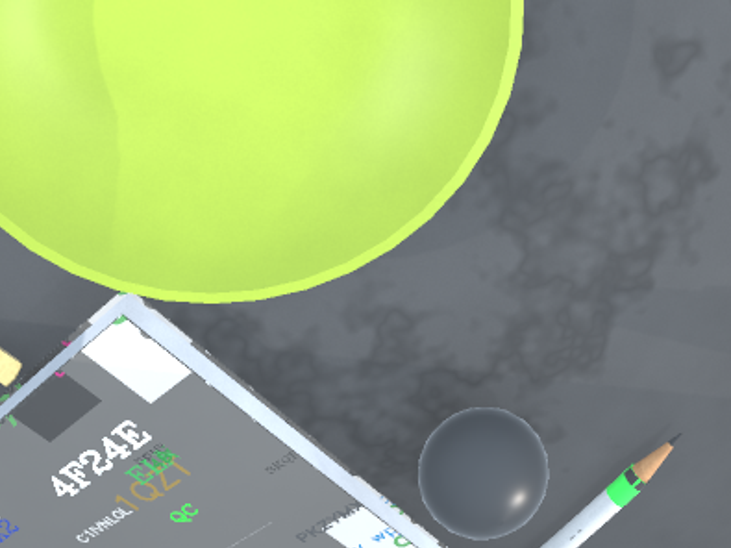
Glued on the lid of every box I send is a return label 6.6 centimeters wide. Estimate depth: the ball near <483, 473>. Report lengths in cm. 23.2
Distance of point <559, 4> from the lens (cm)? 19.7
